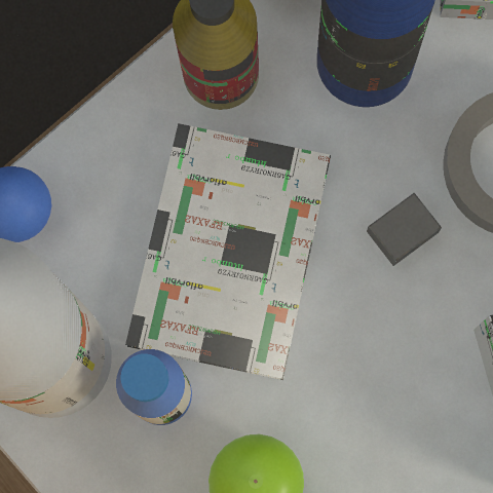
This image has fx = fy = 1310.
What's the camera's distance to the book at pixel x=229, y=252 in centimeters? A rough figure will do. 98 cm
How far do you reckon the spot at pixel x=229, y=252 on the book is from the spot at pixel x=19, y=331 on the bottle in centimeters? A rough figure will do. 29 cm
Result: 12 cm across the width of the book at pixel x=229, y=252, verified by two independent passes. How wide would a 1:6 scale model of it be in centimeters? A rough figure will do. 2 cm
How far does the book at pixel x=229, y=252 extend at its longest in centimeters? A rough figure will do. 18 cm
